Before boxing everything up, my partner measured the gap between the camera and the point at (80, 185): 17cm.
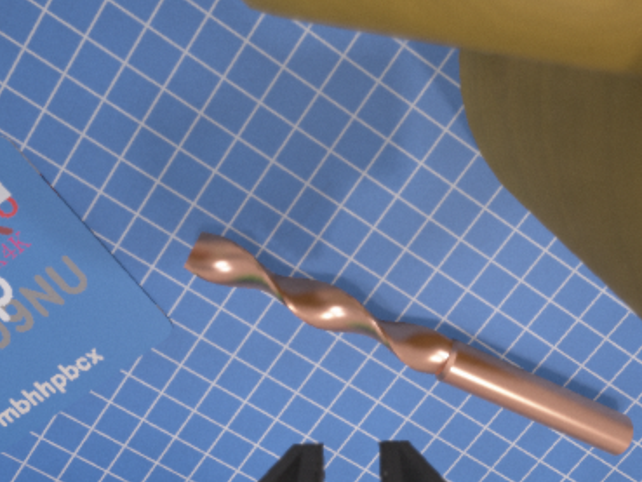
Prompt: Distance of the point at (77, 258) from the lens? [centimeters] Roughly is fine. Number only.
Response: 18

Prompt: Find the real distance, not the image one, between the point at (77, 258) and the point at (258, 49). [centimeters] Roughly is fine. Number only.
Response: 7

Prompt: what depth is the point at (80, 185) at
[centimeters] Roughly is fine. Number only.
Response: 17

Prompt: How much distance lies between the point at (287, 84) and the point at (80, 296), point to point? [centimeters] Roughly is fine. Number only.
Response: 8

